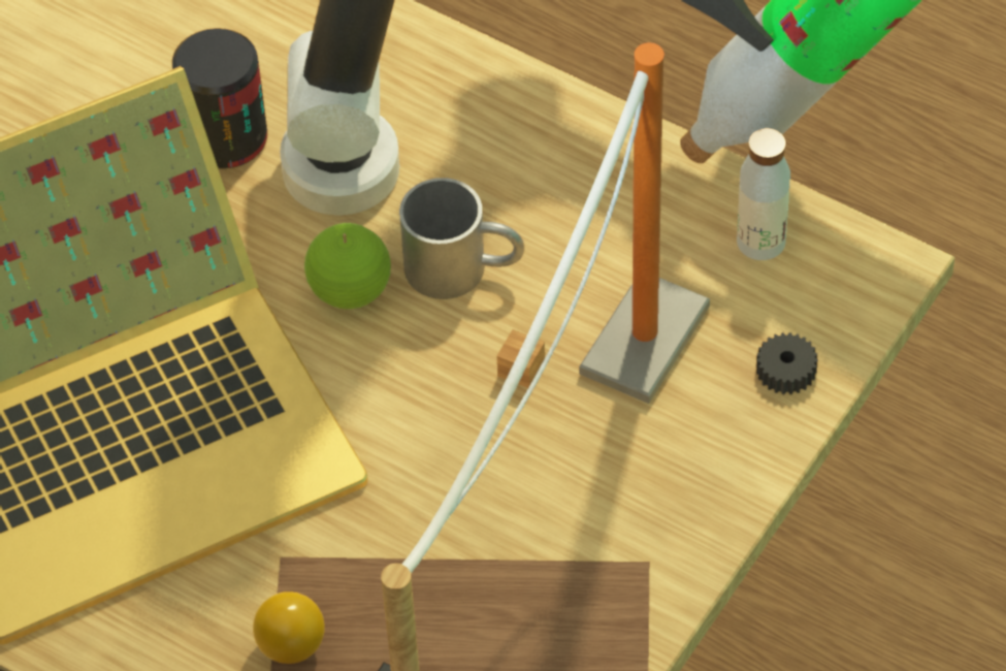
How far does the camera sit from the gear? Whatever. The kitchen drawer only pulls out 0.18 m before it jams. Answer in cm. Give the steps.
Real size ≈ 5.1 cm
Endpoints: (756, 363), (817, 363)
Size in the image = 817 - 756 = 61 px
Focal length ≈ 3440 px
Depth = focal length * real size / size in the image = 3440 * 5.1 / 61 = 287.6 cm
